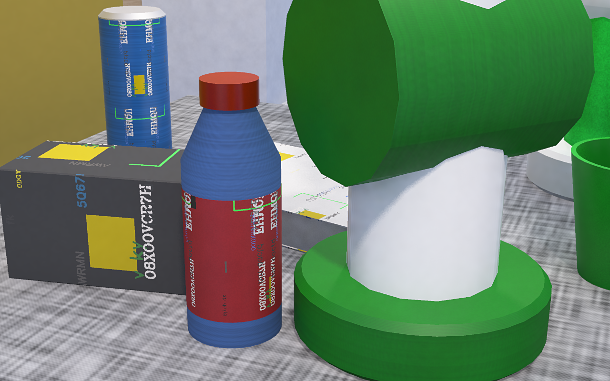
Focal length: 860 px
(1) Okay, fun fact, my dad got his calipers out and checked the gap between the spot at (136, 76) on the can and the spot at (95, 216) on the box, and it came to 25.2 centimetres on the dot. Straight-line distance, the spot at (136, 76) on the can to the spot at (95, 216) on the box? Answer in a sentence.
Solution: Going straight from the spot at (136, 76) on the can to the spot at (95, 216) on the box covers 25.2 centimetres.
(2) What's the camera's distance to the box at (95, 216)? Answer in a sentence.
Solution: Measured from the camera, the box at (95, 216) is 61.2 centimetres away.
